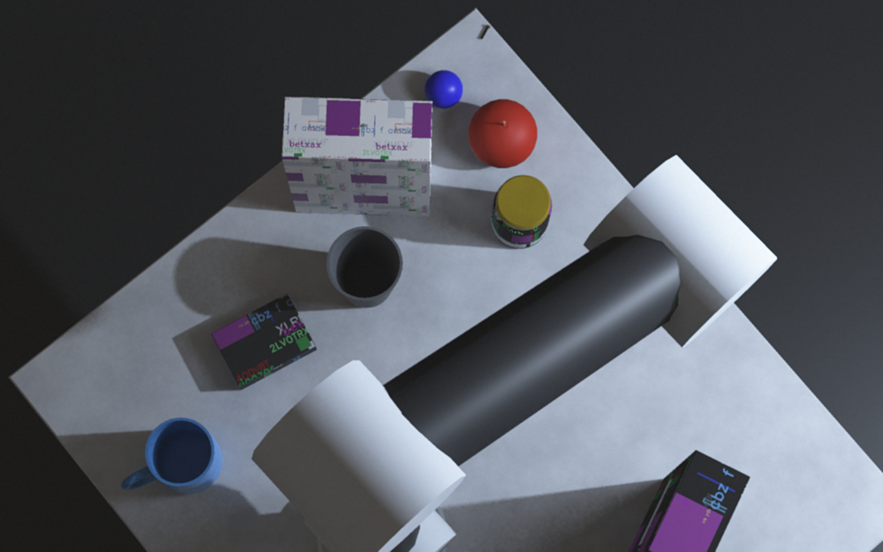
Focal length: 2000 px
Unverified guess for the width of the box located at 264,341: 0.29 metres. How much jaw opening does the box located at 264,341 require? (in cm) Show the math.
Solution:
Depth ≈ 215.3 cm
Endpoints: (225, 362), (302, 321)
Apparent span = sqrt((302 - 225)^2 + (362 - 321)^2) = 87 px
Real span = depth * apparent span / focal length = 215.3 * 87 / 2000 = 9.4 cm
